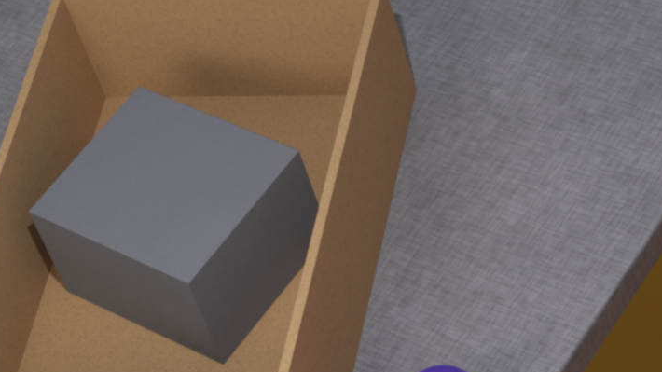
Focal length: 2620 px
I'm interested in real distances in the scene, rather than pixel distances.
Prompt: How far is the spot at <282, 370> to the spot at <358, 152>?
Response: roughly 0.21 m

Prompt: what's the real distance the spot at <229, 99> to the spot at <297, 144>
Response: roughly 0.08 m

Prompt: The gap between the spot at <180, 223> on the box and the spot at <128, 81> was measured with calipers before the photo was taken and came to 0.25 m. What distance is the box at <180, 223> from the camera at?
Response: roughly 1.86 m

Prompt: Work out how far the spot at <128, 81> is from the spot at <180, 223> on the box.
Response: 0.25 m

